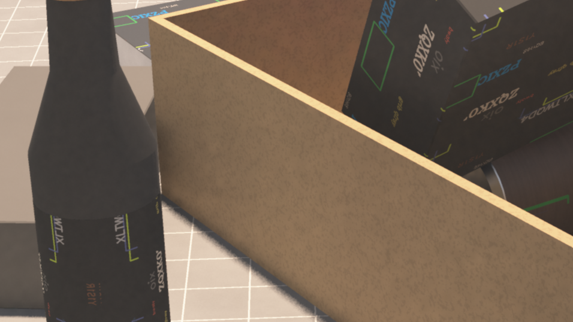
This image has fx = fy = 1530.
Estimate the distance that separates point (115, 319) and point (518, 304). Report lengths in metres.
It's about 0.19 m.
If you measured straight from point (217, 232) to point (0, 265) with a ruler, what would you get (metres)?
Around 0.15 m, point to point.
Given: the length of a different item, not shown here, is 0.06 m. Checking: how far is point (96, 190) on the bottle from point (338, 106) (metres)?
Just about 0.37 m.
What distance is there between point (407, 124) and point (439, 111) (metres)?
My estimate is 0.04 m.
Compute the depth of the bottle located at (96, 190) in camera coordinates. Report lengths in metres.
Maybe 0.68 m.
